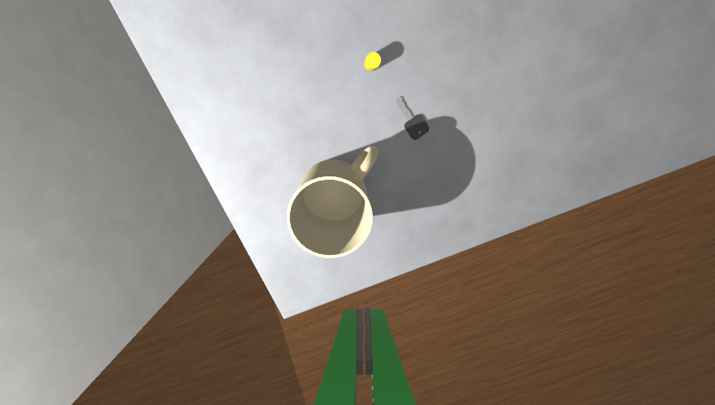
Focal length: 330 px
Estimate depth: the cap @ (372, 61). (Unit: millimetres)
345

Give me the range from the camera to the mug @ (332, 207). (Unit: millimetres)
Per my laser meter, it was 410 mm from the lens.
410

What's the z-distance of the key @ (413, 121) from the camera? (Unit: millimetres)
387

